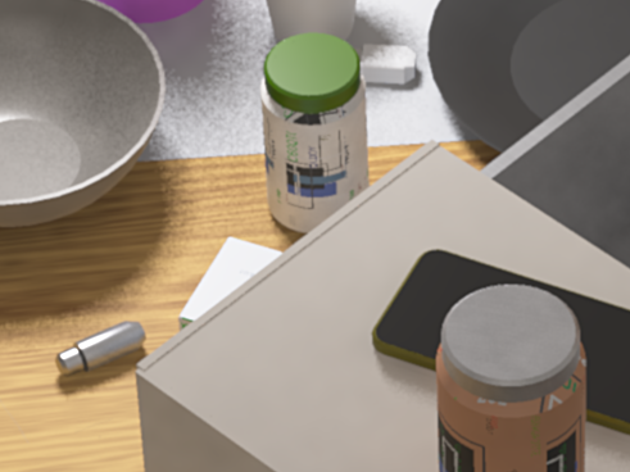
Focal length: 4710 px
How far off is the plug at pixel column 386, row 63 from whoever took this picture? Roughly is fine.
roughly 2.9 m
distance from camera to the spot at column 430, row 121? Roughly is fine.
roughly 2.9 m
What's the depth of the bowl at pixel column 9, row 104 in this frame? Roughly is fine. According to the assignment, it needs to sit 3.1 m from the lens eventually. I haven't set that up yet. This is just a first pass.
roughly 2.9 m
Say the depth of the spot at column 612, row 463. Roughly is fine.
roughly 2.2 m
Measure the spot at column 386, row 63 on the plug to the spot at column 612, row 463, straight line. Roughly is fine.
roughly 0.7 m
